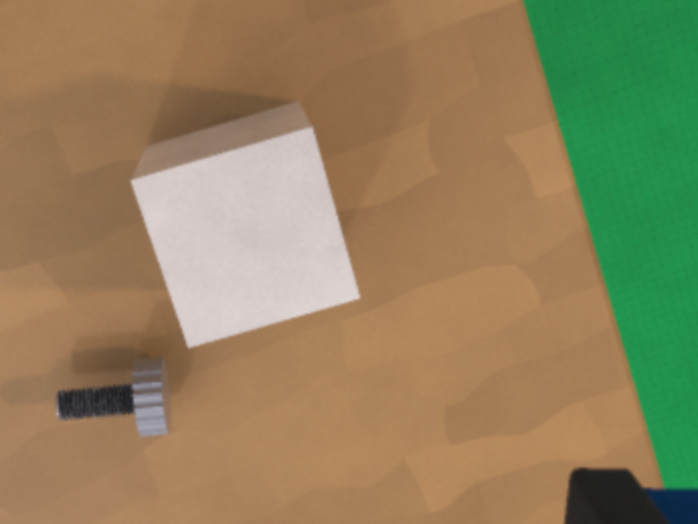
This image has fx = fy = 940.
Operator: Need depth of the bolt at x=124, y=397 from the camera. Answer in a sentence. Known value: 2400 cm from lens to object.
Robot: 2400 cm can't be right. It looks like about 28.4 cm.
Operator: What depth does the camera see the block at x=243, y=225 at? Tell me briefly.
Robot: Approximately 24 cm.
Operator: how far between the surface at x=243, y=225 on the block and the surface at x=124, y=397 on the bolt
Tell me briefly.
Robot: 7.9 cm
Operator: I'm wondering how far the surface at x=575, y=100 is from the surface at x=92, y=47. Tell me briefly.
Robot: Approximately 103.1 cm.
